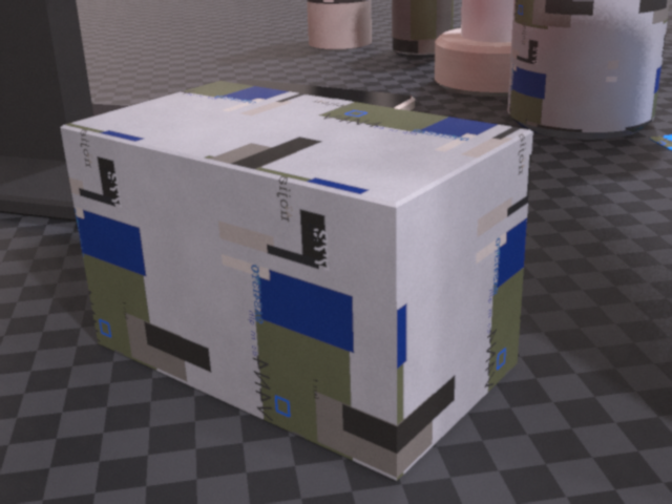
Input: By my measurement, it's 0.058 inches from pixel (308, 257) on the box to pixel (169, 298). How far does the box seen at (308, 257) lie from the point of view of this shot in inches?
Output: Approximately 8.4 inches.
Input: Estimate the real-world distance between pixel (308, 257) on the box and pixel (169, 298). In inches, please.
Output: It looks closer to 2.5 inches, so I'd double-check that 0.058 inches.
